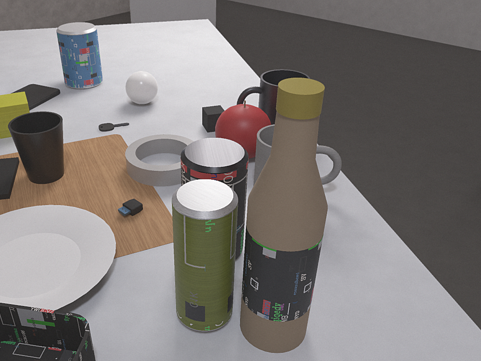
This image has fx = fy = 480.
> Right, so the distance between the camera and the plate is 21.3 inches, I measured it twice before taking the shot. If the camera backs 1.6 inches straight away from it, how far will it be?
That would be 22.9 inches.
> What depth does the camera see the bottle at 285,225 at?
The depth at the bottle at 285,225 is 14.2 inches.
